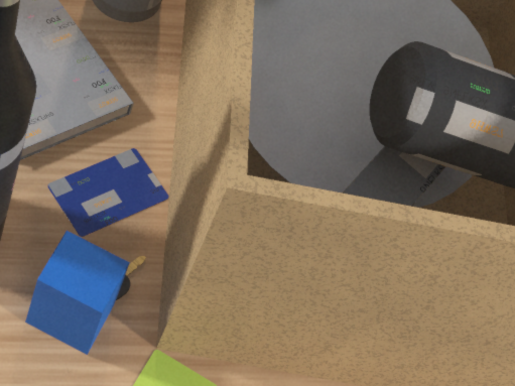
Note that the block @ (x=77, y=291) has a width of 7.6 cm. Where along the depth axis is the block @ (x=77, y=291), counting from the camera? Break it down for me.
Physical span = 7.6 cm (given)
Edge pixels: (41, 273), (111, 310)
Apparent span = √((111 - 41)² + (310 - 273)²) = 79 px
Focal length ≈ 1450 px
Distance = focal length · physical span / apparent span = 1450 · 7.6 / 79 = 139.5 cm
